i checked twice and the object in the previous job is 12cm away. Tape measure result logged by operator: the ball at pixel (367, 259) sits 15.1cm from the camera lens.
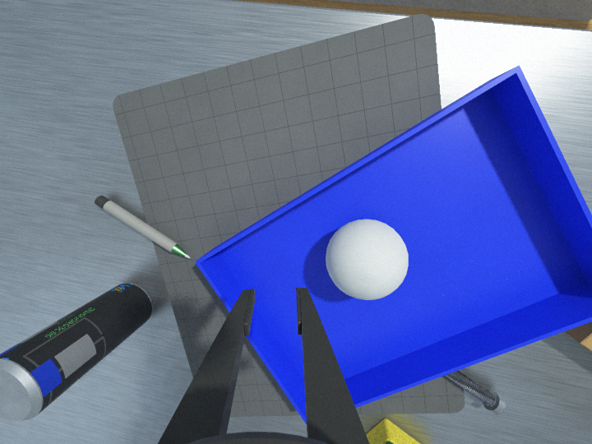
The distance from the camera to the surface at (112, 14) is 19.3cm.
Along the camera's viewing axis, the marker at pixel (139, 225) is 21.5cm out.
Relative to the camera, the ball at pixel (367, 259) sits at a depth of 15.1cm.
